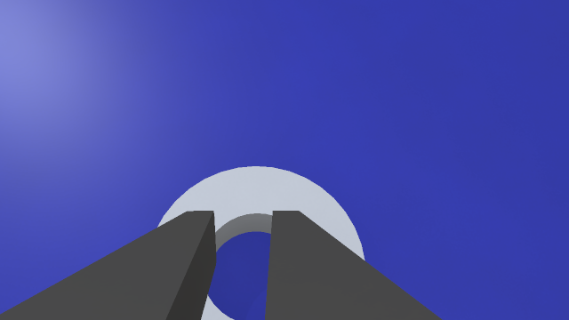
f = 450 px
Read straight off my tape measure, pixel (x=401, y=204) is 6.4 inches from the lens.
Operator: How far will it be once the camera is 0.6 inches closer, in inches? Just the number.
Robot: 5.8
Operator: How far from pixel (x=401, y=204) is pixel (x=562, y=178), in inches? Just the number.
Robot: 2.6
